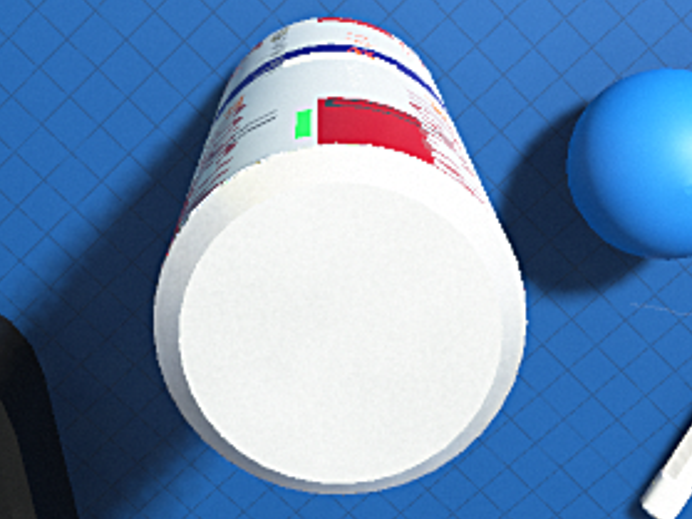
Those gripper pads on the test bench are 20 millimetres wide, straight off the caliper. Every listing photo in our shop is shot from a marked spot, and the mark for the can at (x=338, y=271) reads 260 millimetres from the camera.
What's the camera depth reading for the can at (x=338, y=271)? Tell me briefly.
It's 260 millimetres.
